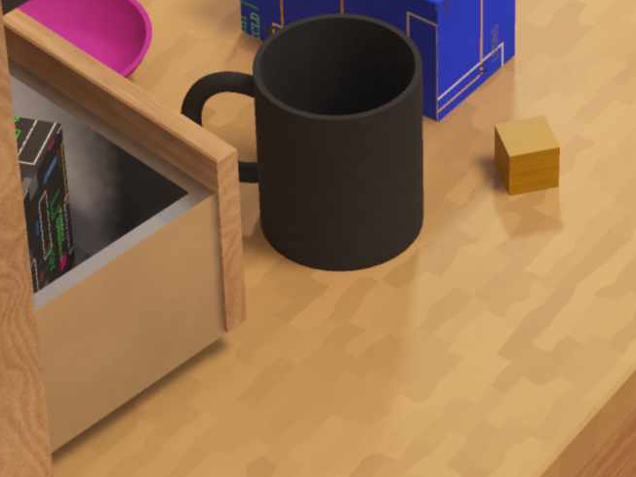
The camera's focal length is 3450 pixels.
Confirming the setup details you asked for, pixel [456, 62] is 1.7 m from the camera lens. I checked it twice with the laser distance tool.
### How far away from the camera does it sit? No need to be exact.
I'll go with the given 1.7 m.

